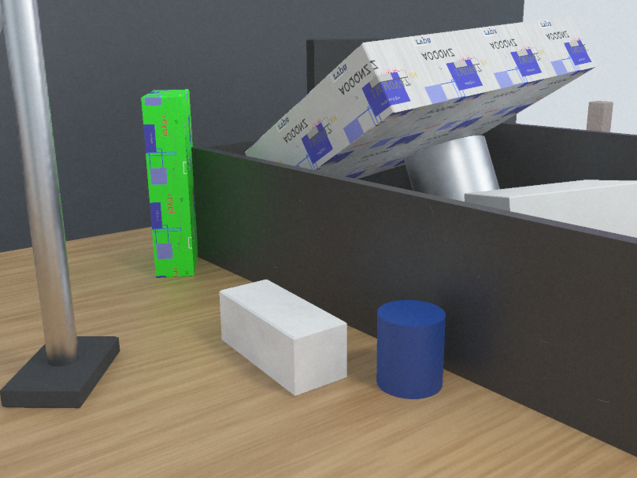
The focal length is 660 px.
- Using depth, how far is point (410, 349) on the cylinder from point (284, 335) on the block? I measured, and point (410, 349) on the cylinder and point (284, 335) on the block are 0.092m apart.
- 0.092m
